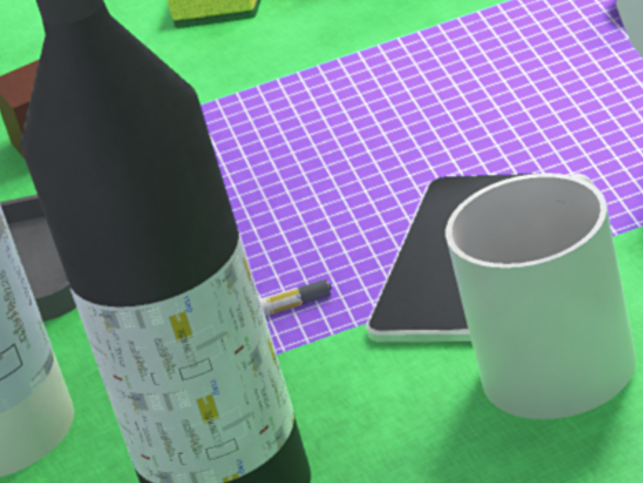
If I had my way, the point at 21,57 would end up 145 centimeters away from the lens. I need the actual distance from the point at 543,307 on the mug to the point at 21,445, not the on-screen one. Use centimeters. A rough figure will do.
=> 31
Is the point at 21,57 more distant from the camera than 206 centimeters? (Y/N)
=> N
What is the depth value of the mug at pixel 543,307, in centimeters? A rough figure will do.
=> 122
